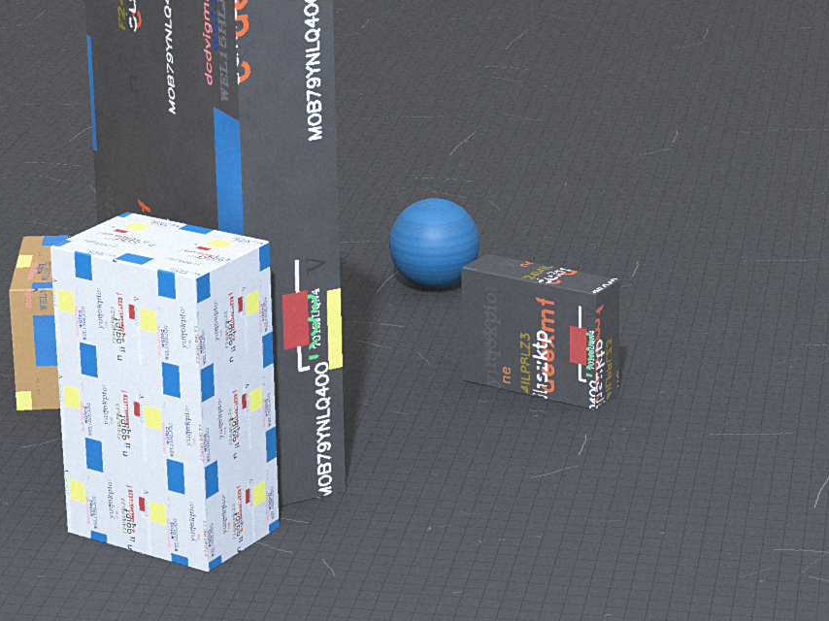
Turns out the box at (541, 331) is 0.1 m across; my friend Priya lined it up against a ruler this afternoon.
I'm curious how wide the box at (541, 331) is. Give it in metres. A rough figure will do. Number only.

0.1

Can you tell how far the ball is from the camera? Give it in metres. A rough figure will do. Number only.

1.9

